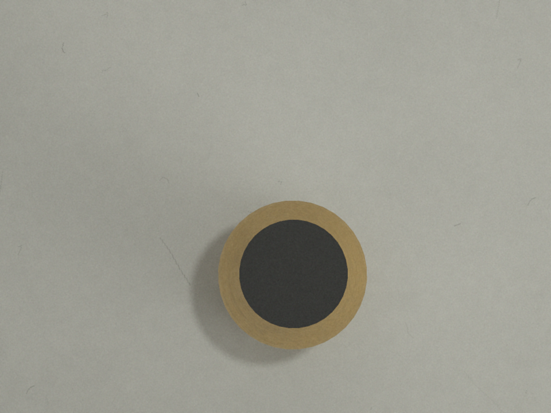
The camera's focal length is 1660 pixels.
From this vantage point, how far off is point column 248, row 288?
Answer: 0.458 m
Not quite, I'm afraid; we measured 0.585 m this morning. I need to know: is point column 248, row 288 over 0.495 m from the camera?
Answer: yes
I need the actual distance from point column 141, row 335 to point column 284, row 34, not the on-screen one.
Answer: 0.148 m
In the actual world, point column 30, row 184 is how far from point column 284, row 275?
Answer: 0.192 m
